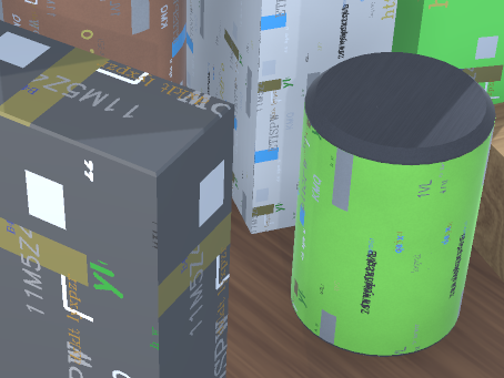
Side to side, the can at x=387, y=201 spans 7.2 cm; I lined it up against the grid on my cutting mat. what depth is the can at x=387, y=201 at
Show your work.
Actual size = 7.2 cm (as stated)
Edge pixels: (297, 189), (477, 219)
Apparent size = sqrt((477 - 297)^2 + (219 - 189)^2) = 182 px
Focal length ≈ 1370 px
Distance = focal length * actual size / apparent size = 1370 * 7.2 / 182 = 54.2 cm
